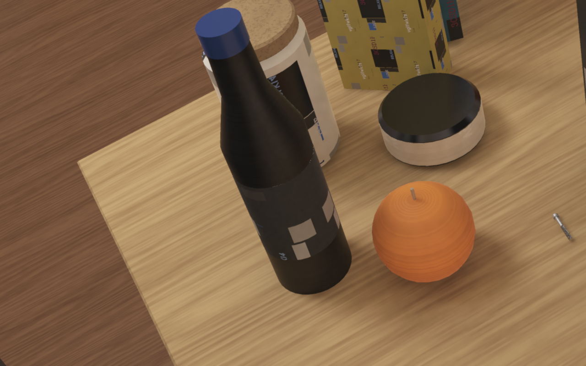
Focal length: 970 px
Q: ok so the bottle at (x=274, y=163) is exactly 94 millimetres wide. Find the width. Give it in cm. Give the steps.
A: True size ≈ 9.4 cm (from the question)
No estimate is needed, so the answer is 9.4 cm.
